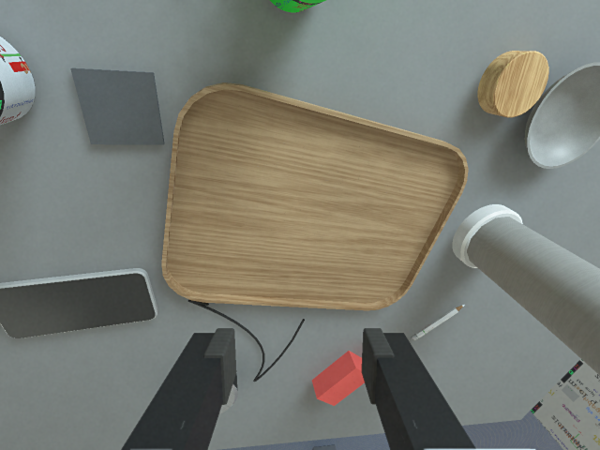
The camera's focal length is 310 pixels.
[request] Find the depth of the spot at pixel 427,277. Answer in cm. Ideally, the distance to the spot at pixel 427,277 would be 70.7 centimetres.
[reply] 43.7 centimeters
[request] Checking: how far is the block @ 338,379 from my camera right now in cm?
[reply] 46.3 centimeters
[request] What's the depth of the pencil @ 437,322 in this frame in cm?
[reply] 48.6 centimeters
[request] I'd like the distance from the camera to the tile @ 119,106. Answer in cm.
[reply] 24.8 centimeters
